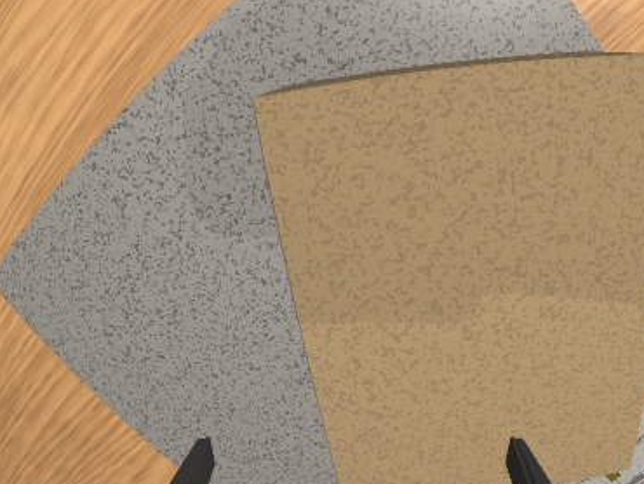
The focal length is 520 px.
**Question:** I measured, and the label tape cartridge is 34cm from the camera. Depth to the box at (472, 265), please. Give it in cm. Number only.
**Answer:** 19.2

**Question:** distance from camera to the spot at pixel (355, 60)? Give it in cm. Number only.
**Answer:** 24.7

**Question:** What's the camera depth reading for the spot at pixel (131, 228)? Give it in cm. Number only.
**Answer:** 29

